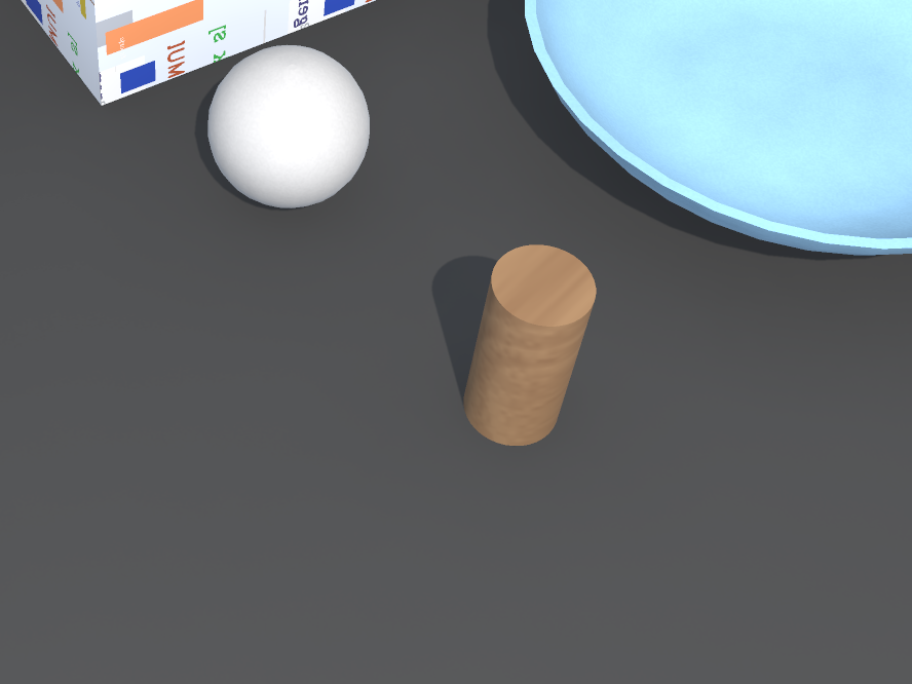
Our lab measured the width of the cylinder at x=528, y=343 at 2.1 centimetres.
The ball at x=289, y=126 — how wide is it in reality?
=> 3.9 centimetres.
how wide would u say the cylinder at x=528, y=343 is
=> 2.1 centimetres.
